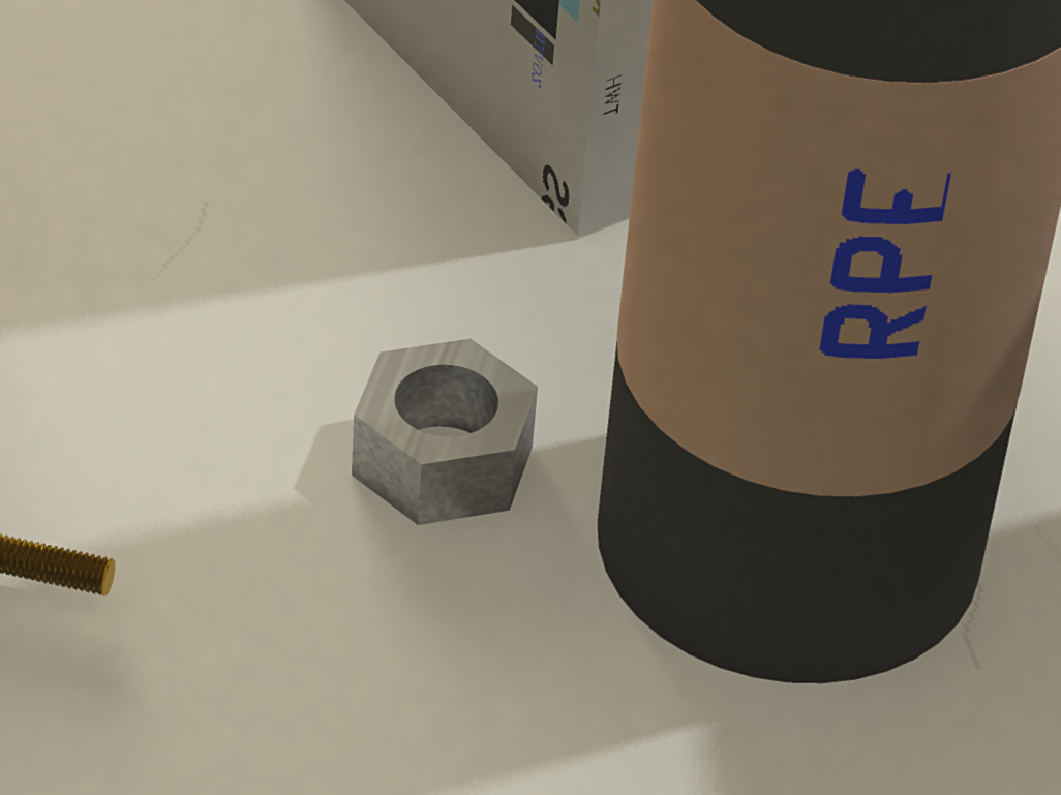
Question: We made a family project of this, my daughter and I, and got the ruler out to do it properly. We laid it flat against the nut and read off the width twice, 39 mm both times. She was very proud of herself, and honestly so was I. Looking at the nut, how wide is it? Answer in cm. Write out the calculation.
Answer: True size ~ 3.9 cm (your figure)
There's nothing to calculate: the width is 3.9 cm.
